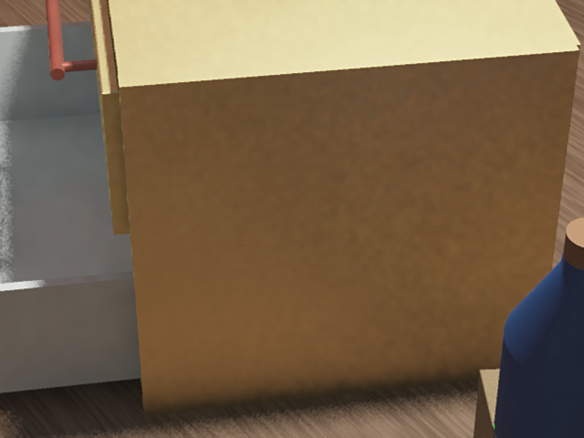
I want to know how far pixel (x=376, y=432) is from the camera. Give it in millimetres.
1214 millimetres
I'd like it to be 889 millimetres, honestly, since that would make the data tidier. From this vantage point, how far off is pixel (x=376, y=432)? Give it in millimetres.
1214 millimetres
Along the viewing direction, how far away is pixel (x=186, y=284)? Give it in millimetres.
1157 millimetres
